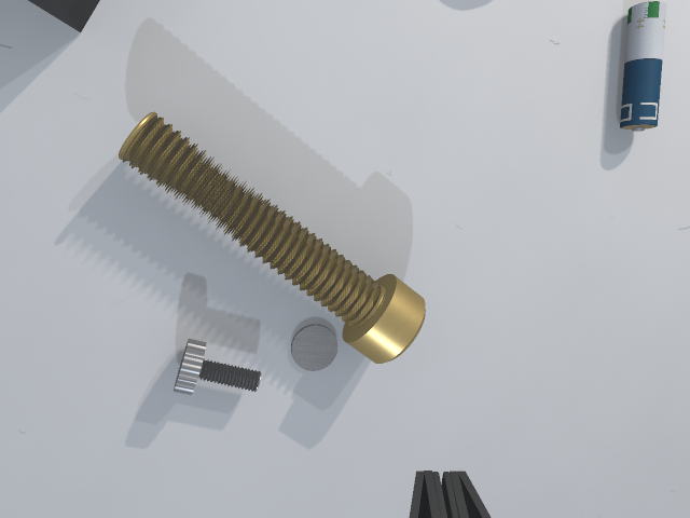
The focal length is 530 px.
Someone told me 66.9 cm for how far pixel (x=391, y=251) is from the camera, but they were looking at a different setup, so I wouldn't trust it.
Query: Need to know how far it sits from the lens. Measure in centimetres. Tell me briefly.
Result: Looks like 21.6 cm.
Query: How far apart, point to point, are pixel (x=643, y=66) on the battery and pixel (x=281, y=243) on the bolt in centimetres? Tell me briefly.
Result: Around 16.9 cm.
